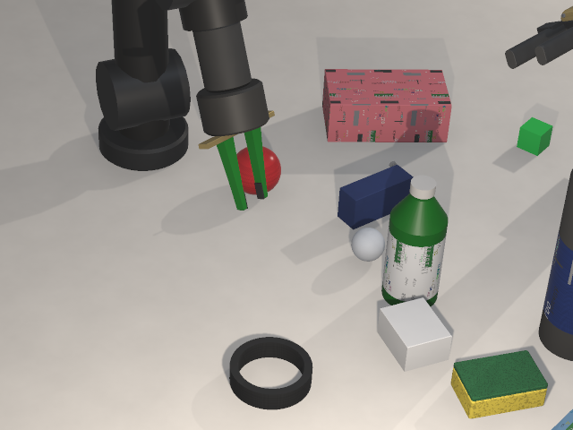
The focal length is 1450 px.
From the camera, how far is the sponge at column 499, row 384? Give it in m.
I'd say 1.62m.
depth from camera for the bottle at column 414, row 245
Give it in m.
Maybe 1.7m.
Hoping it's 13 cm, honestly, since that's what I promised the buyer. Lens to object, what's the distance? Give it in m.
It's 1.7m away.
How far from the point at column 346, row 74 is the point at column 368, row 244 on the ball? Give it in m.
~0.35m
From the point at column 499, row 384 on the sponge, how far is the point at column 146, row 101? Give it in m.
approx 0.62m
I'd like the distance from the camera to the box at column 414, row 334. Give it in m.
The box at column 414, row 334 sits about 1.67m away.
